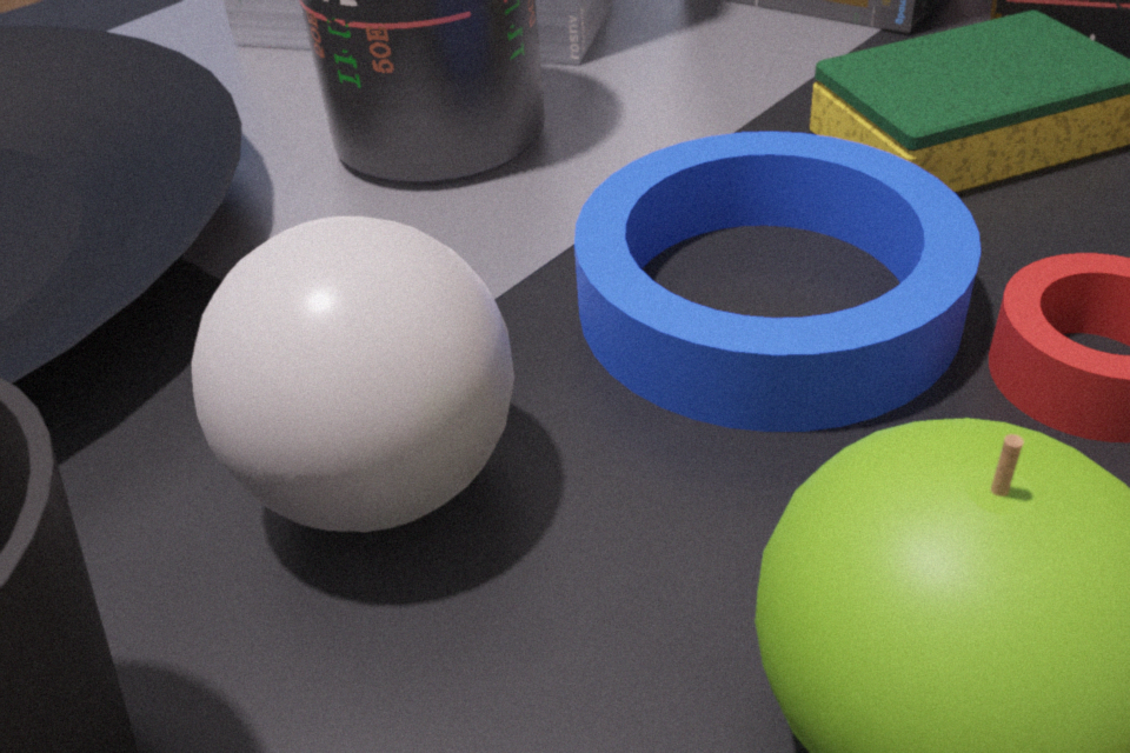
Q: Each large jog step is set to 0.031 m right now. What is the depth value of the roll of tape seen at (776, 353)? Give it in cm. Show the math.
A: Real size: about 9.5 cm
Endpoints: (577, 281), (972, 281)
Size in the image = 972 - 577 = 395 px
Focal length: about 1070 px
Distance = focal length * real size / size in the image = 1070 * 9.5 / 395 = 25.7 cm
